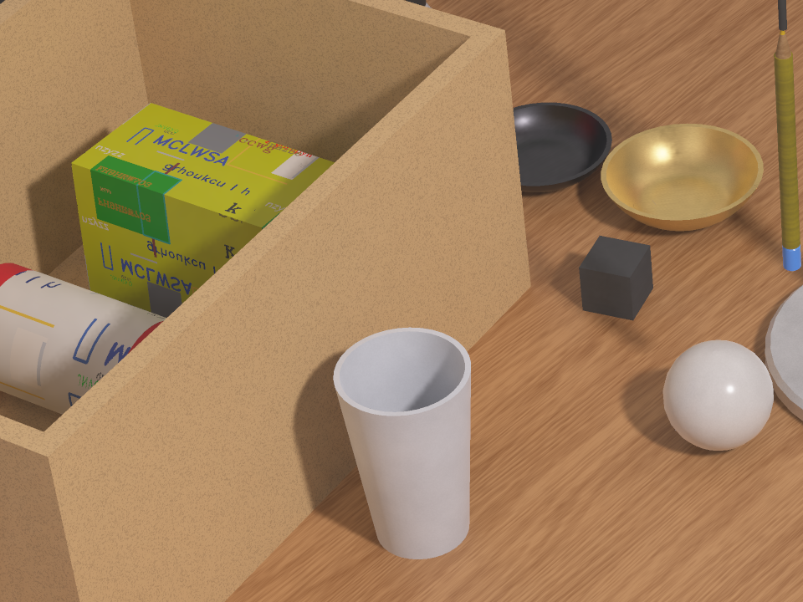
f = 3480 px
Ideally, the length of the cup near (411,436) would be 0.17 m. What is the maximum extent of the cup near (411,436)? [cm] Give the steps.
Depth ≈ 173.6 cm
Opposite edges: (401, 328), (401, 557)
Size in the image = 557 − 328 = 229 px
Physical size = depth × size in the image / focal length = 173.6 × 229 / 3480 = 11.4 cm
